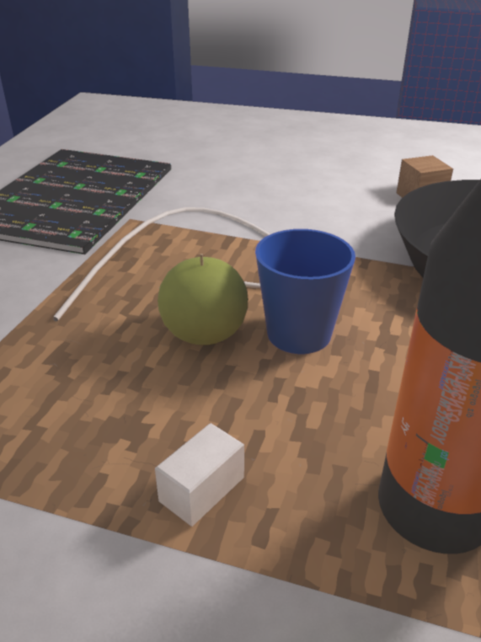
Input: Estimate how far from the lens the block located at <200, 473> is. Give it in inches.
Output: Approx. 14.7 inches
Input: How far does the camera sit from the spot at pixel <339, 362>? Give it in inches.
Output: Approx. 20.2 inches
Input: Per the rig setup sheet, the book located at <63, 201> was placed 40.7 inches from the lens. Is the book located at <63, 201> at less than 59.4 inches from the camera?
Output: Yep
